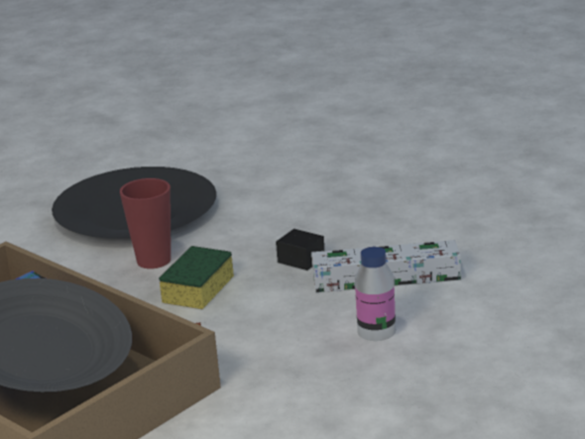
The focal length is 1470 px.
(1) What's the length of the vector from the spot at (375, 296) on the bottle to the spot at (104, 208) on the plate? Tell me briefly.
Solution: roughly 55 cm
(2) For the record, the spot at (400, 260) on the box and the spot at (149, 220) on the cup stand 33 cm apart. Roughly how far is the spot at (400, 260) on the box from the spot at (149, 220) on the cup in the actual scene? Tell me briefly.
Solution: Straight line: 33 cm.
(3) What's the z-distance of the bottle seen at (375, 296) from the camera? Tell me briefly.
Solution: Depth: 171 cm.
